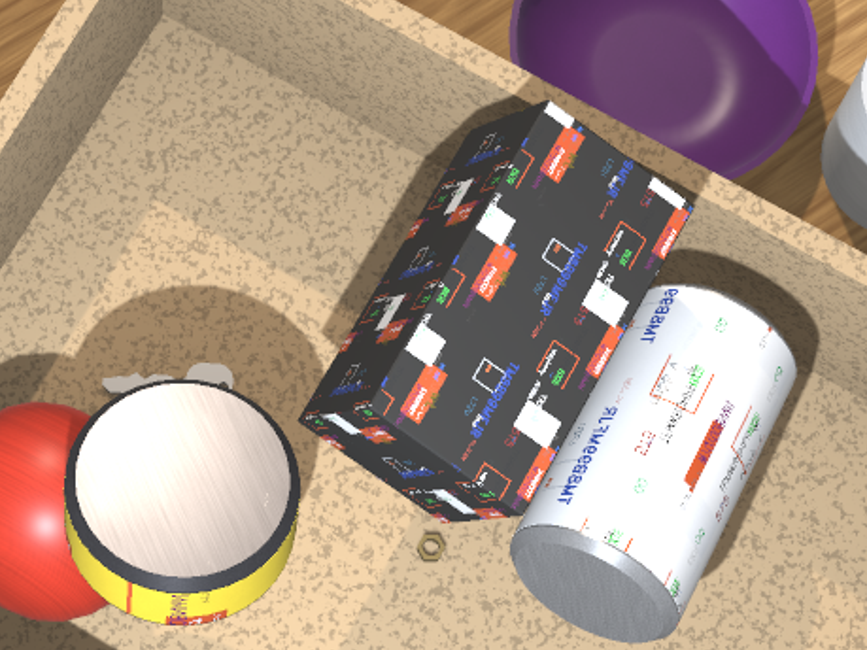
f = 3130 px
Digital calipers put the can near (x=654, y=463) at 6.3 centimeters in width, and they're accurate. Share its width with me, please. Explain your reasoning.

Physical size ≈ 6.3 cm, as given
So the width is 6.3 cm.
